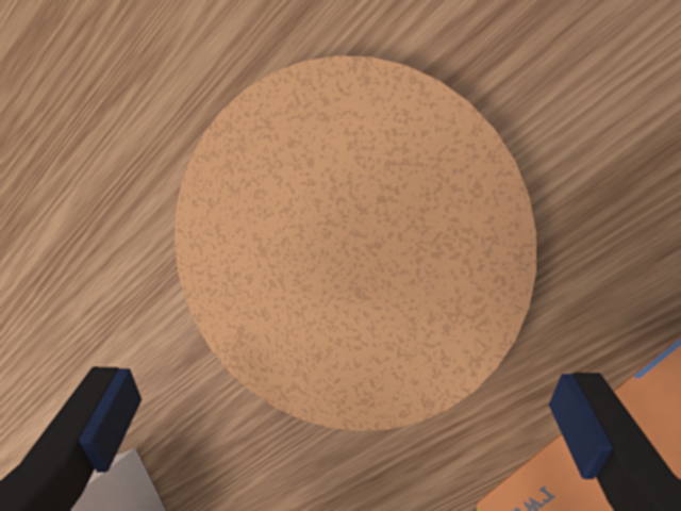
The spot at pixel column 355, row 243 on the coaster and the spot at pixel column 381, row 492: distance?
Approximately 75mm
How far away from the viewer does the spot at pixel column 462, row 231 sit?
Approximately 105mm
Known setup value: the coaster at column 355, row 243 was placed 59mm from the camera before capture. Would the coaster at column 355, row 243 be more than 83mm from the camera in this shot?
Nope
